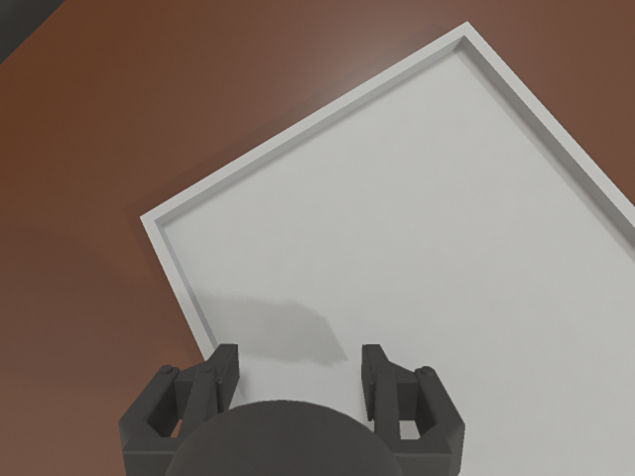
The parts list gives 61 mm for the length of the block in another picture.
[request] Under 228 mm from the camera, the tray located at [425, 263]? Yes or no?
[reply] Yes
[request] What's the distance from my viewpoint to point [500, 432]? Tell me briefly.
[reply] It's roughly 164 mm from the lens.
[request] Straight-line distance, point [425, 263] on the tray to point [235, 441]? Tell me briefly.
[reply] It comes to 129 mm.
